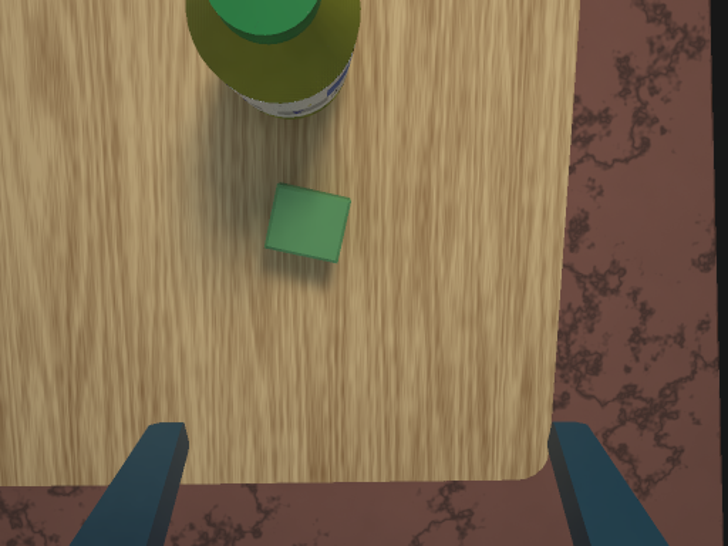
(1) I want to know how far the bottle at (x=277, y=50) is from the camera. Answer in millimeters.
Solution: ~184 millimetres
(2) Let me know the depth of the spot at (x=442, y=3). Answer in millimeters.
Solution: ~294 millimetres
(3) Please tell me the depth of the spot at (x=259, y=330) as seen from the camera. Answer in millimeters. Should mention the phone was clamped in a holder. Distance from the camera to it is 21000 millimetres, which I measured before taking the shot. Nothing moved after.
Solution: I think there's been a mix-up: it looks like 313 millimetres, not 21000 millimetres.
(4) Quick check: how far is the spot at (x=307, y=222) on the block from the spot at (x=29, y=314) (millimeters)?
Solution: ~141 millimetres
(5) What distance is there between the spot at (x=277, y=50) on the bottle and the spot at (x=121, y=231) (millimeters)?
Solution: ~153 millimetres
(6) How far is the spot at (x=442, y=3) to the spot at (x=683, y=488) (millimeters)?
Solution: ~272 millimetres
